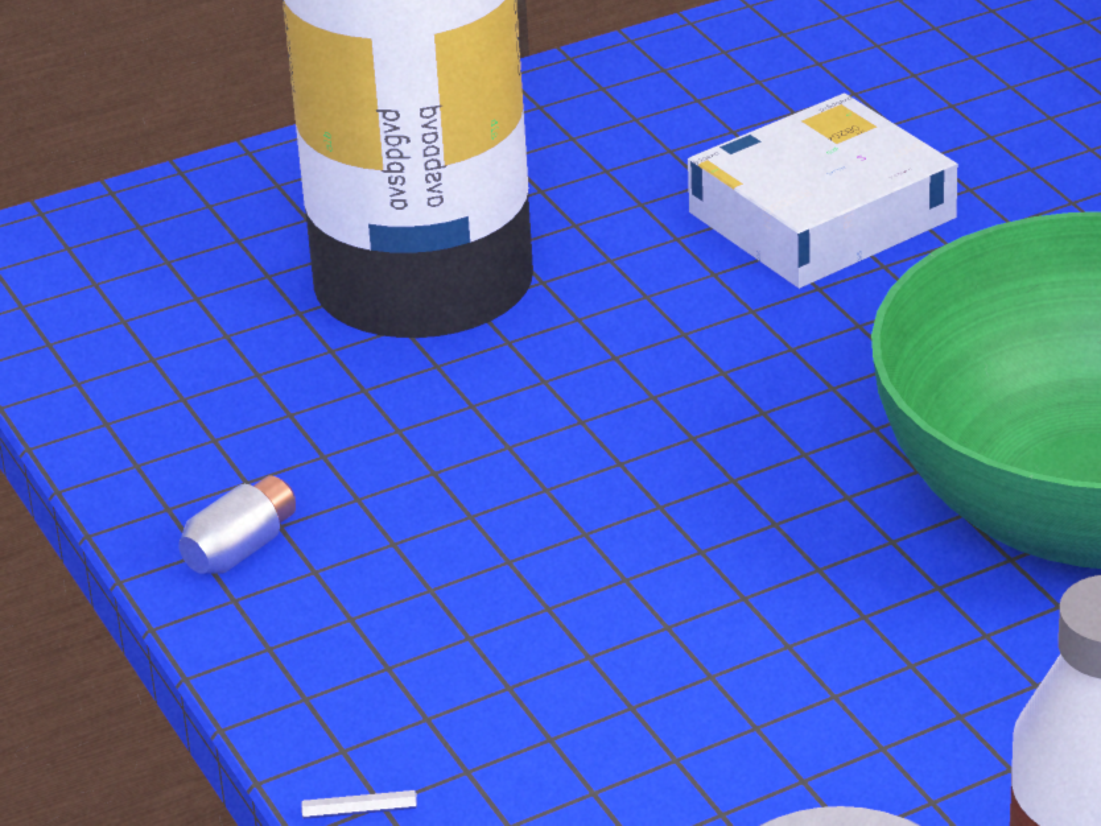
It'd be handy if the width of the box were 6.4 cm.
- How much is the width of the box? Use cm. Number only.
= 9.3
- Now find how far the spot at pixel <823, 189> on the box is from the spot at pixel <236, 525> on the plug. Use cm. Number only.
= 29.3
